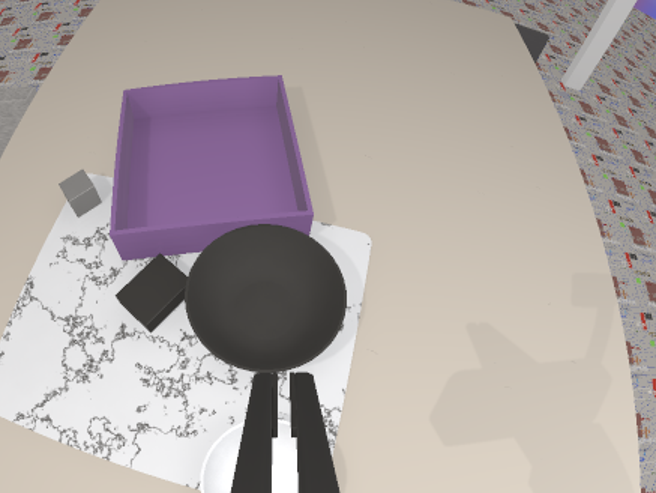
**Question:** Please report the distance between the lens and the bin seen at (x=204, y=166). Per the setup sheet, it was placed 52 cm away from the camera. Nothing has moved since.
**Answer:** 52 cm

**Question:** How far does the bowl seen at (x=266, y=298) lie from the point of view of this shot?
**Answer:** 44.5 cm

